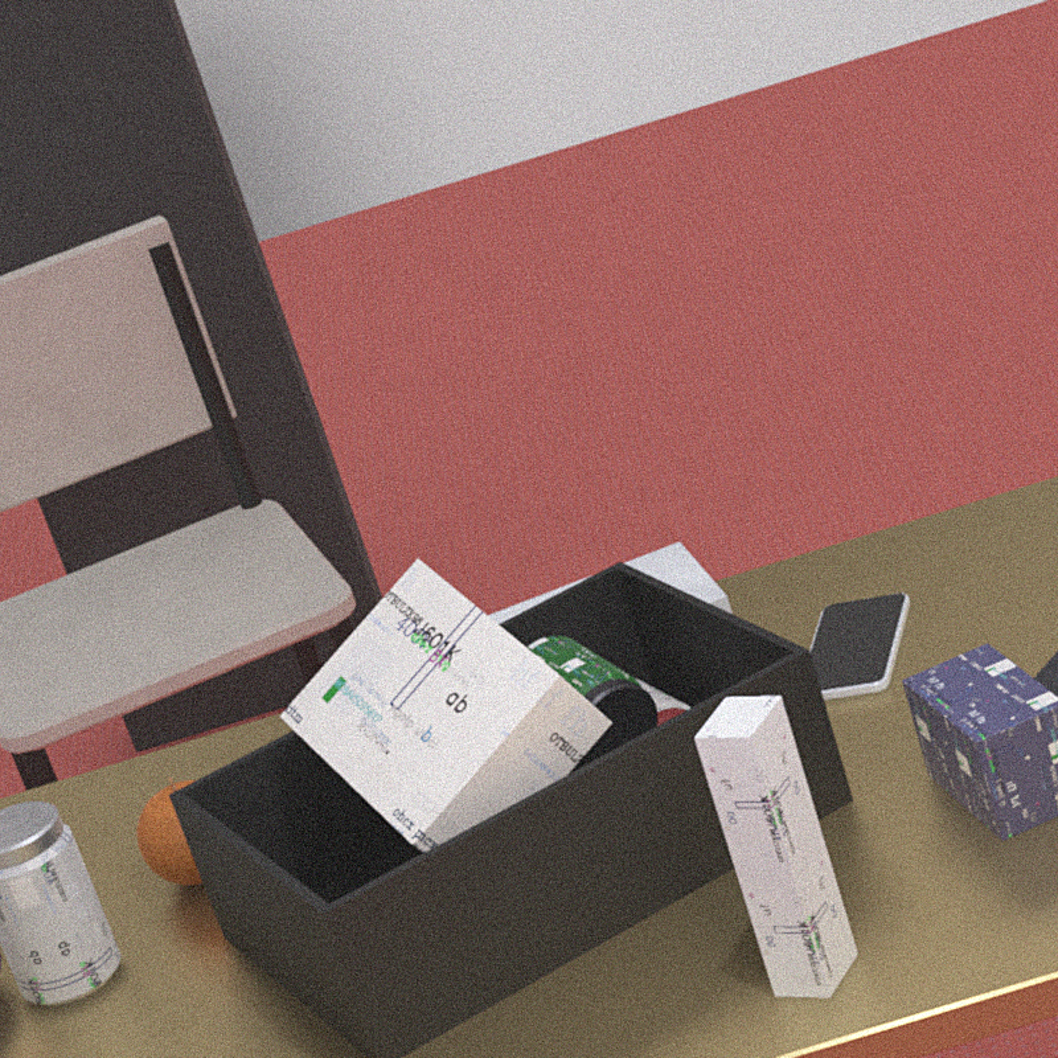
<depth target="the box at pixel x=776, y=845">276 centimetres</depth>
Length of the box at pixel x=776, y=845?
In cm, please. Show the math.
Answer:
Depth = 276.0 cm (given)
Endpoints: (731, 697), (821, 997)
Size in the image = sqrt((821 - 731)^2 + (997 - 697)^2) = 313 px
Focal length: about 3320 px
Actual size = depth * size in the image / focal length = 276.0 * 313 / 3320 = 26.0 cm
